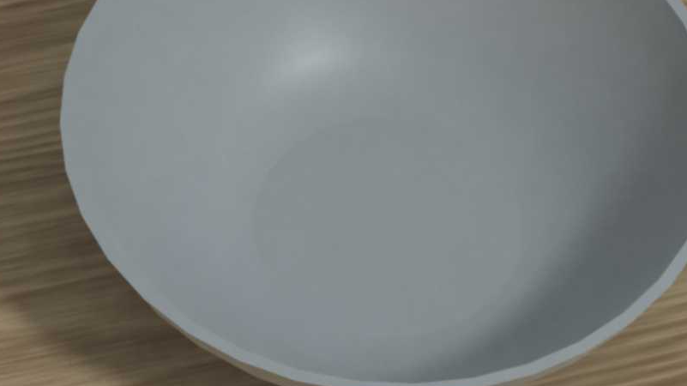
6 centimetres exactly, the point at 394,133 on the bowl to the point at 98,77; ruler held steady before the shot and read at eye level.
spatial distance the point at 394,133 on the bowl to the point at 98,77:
6 centimetres
